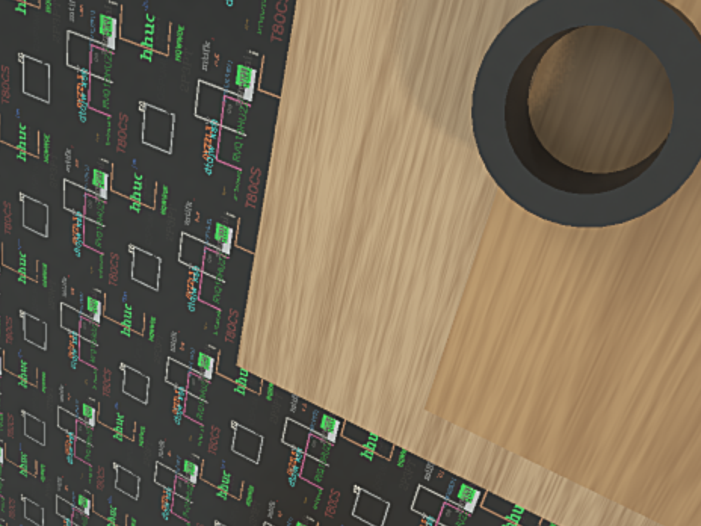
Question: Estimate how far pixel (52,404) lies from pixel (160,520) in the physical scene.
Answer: About 18 inches.

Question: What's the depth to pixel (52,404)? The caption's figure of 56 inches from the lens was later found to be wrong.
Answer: Pixel (52,404) sits about 80 inches away.

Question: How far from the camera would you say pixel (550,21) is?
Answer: Maybe 12 inches.

